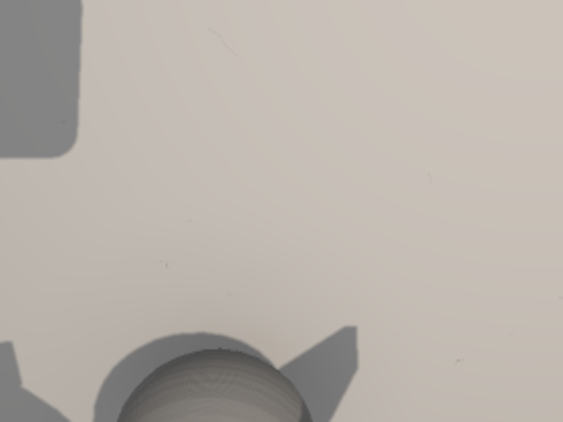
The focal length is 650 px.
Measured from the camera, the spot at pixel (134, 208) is 180 mm away.
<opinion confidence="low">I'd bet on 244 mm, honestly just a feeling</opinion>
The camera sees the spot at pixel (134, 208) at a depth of 180 mm.
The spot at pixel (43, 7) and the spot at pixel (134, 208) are 54 mm apart.
